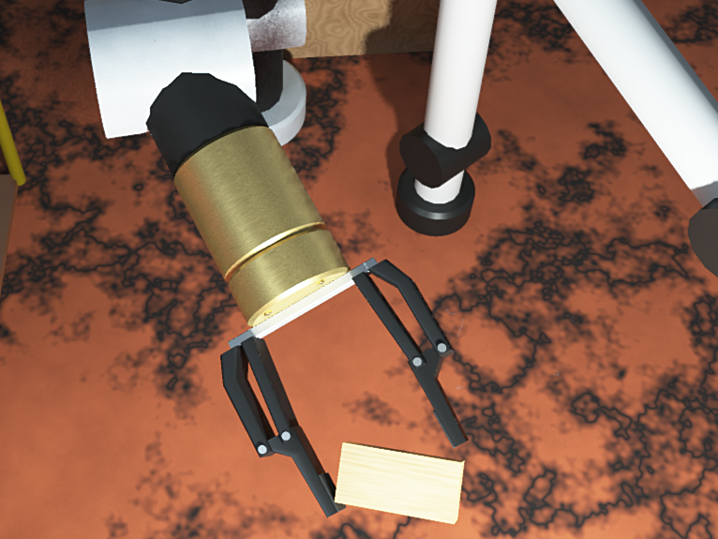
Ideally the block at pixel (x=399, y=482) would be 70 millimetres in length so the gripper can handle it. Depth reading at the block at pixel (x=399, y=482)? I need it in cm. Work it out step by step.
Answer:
Real size ≈ 6.4 cm
Edge pixels: (338, 472), (459, 492)
Size in pixels = √((459 - 338)² + (492 - 472)²) = 123 px
Focal length ≈ 1060 px
Depth = focal length × real size / size in pixels = 1060 × 6.4 / 123 = 55.2 cm
